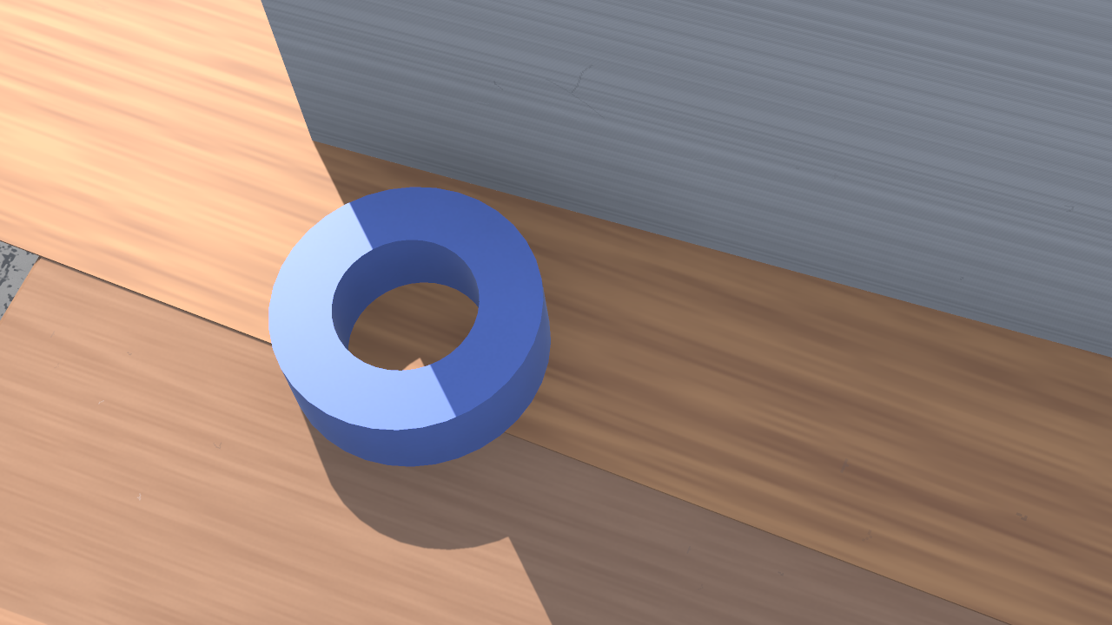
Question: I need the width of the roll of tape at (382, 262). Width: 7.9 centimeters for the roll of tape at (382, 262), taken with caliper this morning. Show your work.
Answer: Physical size: about 7.9 cm, as given
Answer: 7.9 cm
